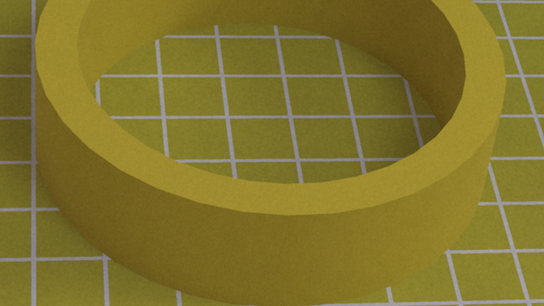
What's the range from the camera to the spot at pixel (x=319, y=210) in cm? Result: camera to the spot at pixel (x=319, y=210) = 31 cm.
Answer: 31 cm
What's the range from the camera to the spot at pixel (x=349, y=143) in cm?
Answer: approx. 36.1 cm
